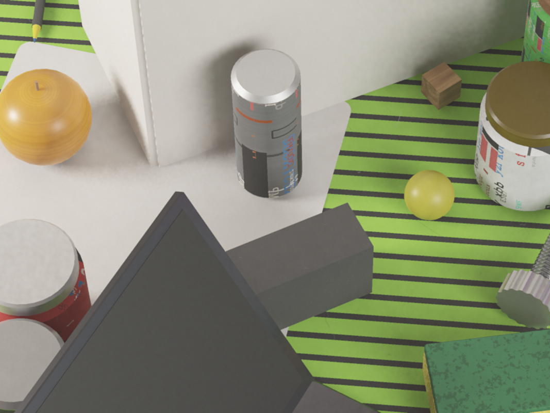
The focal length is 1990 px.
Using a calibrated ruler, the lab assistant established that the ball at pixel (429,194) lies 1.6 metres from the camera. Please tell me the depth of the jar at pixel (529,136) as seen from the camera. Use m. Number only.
1.55
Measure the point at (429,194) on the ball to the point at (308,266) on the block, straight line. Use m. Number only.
0.13
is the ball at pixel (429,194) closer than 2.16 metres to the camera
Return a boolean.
true
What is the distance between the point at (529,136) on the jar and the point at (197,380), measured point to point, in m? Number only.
0.33
